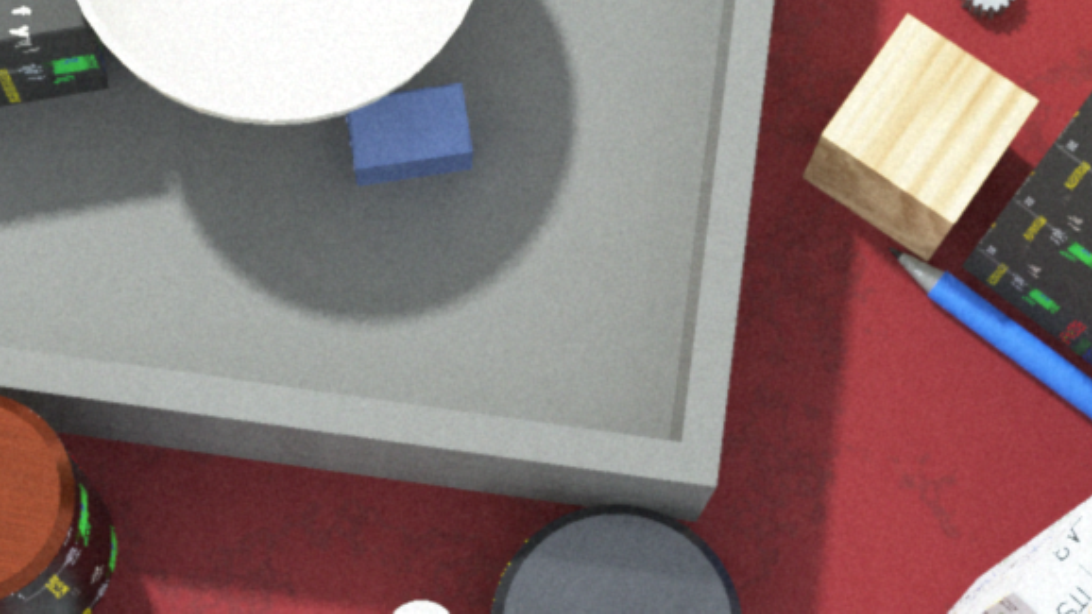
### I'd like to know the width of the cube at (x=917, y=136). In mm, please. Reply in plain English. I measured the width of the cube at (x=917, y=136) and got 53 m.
I think there's been a mix-up: it looks like 53 mm, not 53 m.

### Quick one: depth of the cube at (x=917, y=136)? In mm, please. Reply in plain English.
About 964 mm from the camera.

